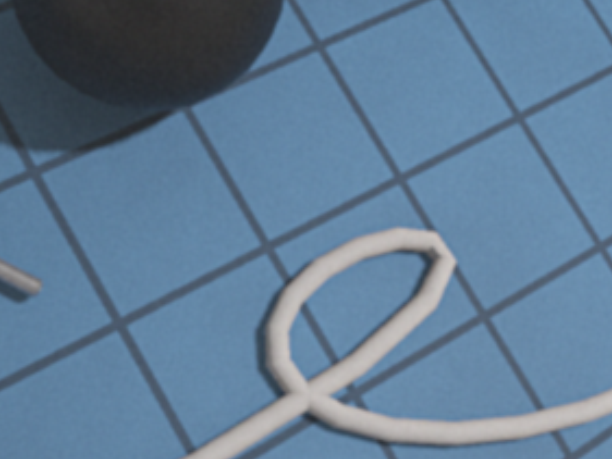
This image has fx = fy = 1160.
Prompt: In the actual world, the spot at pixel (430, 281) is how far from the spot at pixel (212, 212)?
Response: 5.1 cm

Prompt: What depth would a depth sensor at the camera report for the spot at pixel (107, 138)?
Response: 25.5 cm

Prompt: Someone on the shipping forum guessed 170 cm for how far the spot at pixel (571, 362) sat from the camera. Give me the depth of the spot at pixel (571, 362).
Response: 27.1 cm

